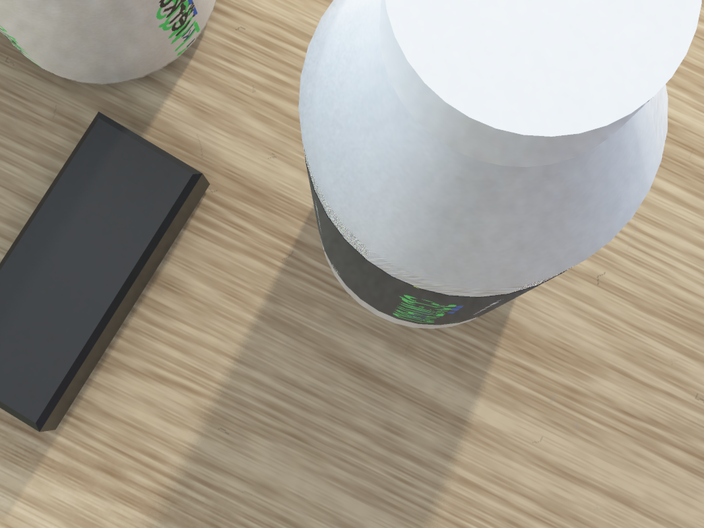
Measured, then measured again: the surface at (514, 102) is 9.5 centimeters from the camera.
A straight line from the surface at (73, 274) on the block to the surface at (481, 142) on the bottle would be 13.9 centimeters long.
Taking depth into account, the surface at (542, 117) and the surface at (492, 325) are 14.1 centimeters apart.
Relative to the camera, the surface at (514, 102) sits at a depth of 9.5 centimeters.
